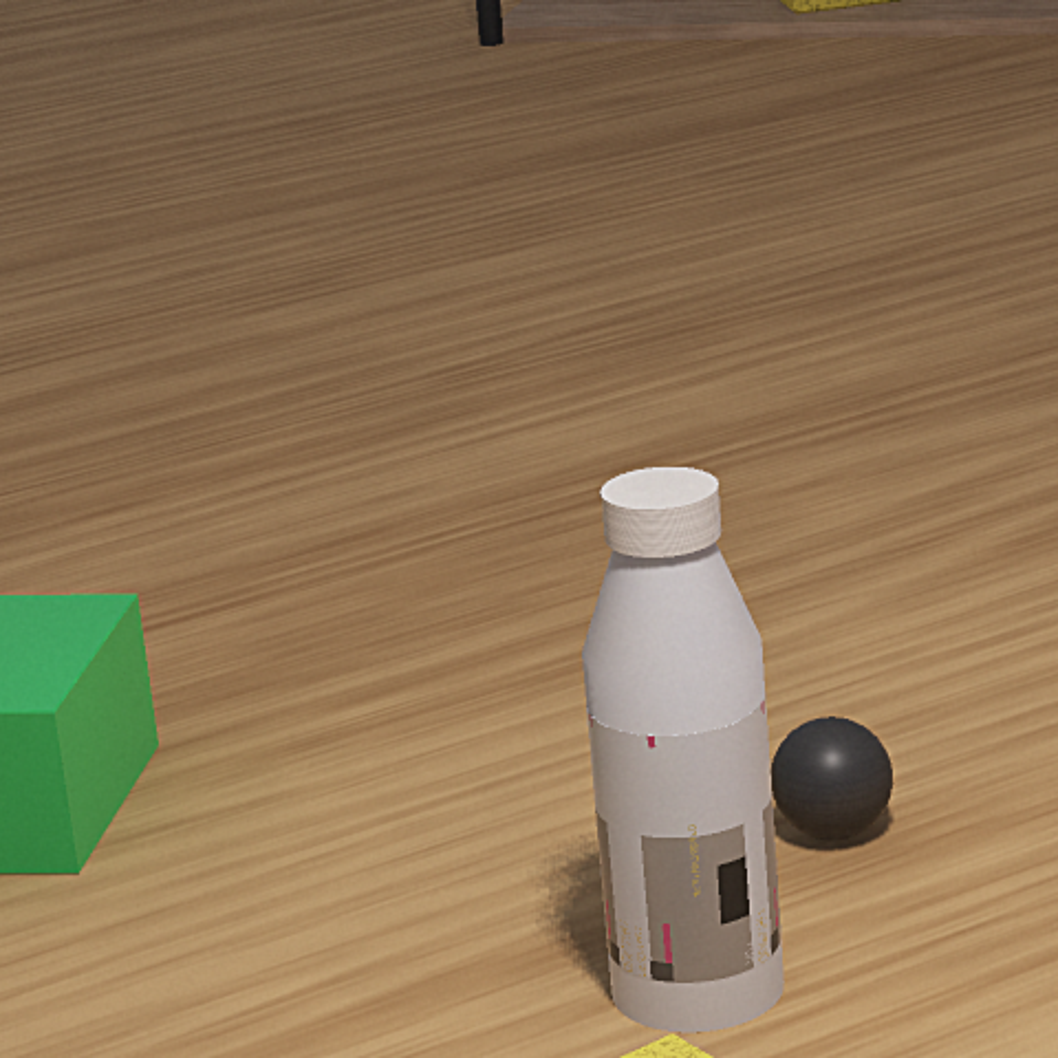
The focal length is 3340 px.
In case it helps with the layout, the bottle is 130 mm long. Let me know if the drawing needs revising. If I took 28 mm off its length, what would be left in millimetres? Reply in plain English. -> That would be 102 mm.
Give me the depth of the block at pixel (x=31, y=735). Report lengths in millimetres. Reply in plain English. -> The camera is 847 mm from the block at pixel (x=31, y=735).
